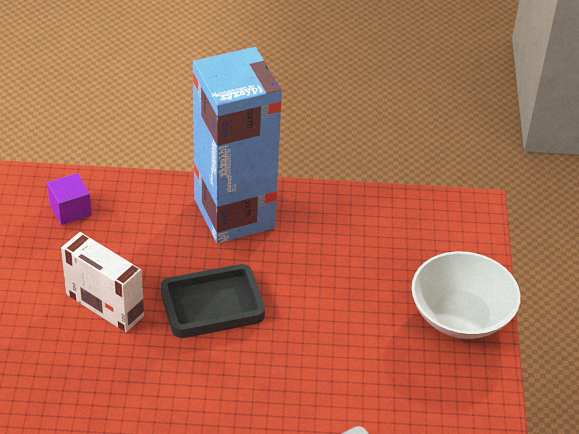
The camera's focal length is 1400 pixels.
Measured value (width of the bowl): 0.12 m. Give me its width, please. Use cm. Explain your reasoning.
Physical size ≈ 12.0 cm (from the question)
There's nothing to calculate: the width is 12.0 cm.
